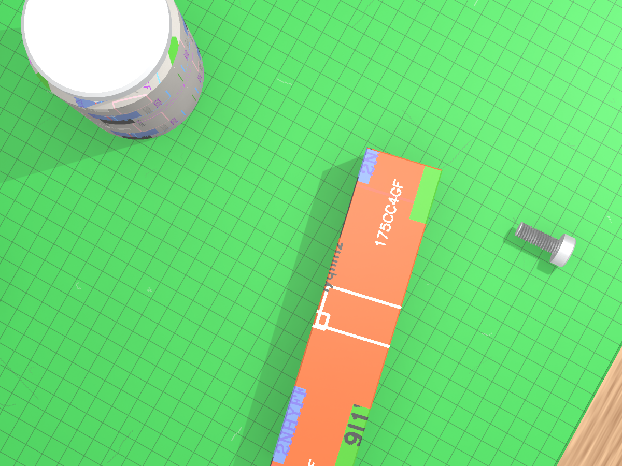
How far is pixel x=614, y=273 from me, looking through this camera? approx. 0.715 m
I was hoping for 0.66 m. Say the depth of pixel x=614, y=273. approx. 0.715 m
